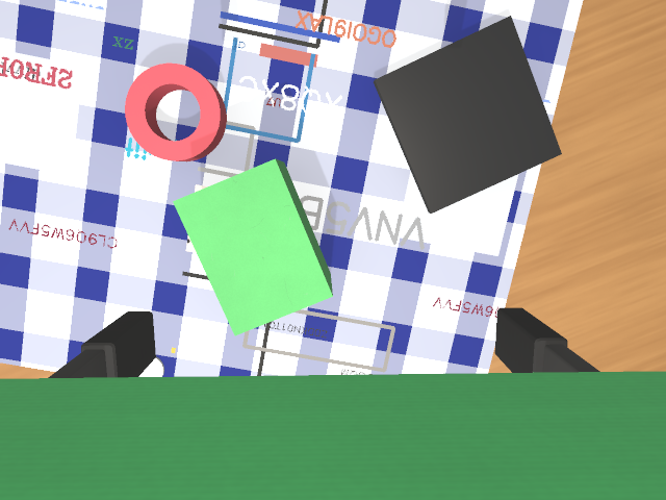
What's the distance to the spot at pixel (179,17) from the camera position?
Estimated at 282 mm.
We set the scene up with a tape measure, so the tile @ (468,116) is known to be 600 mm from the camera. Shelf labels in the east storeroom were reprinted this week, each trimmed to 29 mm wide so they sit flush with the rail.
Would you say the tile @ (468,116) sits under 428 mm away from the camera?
No
